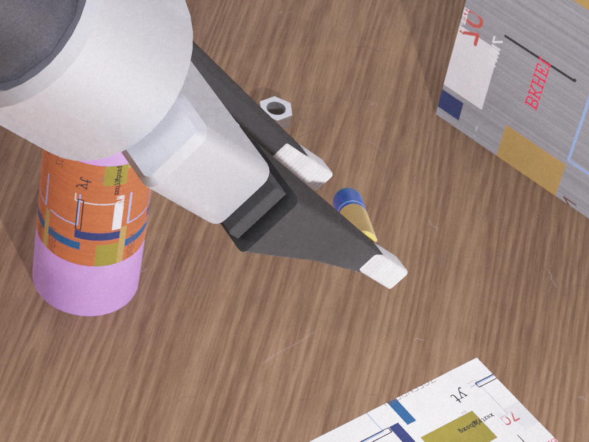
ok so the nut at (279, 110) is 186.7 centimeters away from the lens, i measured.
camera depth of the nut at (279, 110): 186.7 centimeters
